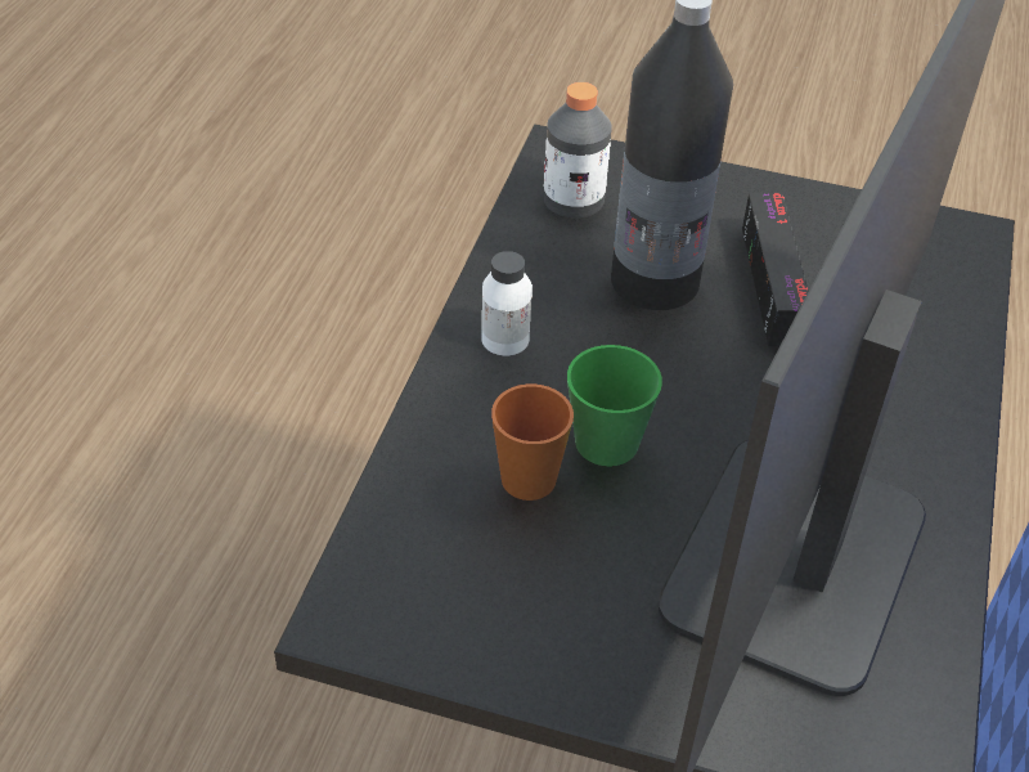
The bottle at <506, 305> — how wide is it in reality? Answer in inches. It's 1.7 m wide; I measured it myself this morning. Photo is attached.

It looks closer to 1.7 in, so I'd double-check that 1.7 m.

